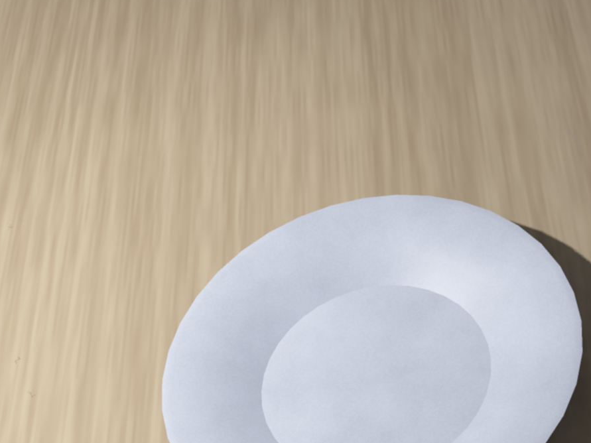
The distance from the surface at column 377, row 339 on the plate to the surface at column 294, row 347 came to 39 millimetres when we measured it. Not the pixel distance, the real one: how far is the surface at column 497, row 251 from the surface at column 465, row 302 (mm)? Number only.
27
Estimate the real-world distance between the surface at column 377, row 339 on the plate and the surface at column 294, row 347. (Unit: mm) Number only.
39
